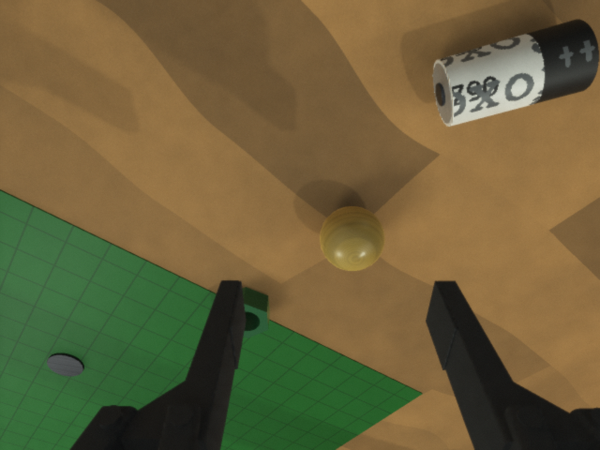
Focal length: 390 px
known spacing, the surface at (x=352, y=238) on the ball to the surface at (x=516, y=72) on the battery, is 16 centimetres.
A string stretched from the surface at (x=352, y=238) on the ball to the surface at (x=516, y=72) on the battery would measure 16 centimetres.
